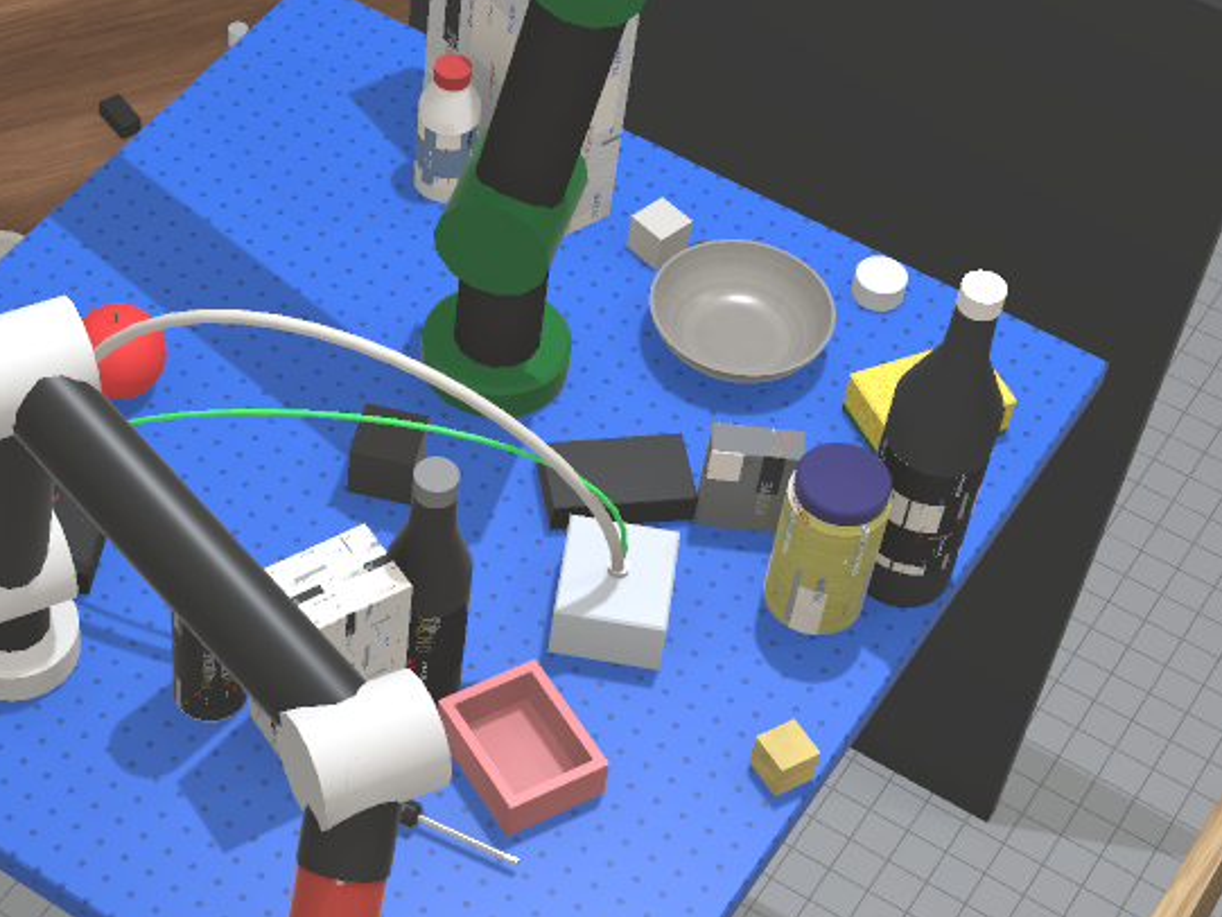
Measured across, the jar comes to 7 cm.
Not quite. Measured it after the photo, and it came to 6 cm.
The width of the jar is 6 cm.
